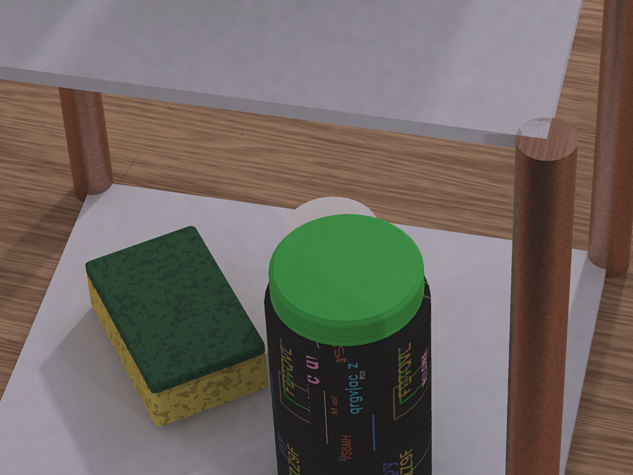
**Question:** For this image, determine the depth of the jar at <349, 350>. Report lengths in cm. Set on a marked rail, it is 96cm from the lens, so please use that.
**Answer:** 96cm

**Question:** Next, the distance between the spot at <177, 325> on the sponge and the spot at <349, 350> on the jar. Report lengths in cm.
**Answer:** approx. 16cm

